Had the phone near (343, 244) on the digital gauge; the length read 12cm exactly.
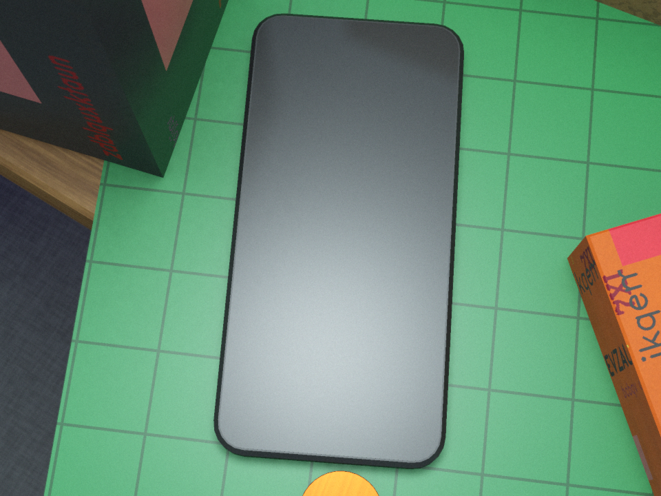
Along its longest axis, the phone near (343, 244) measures 12cm.
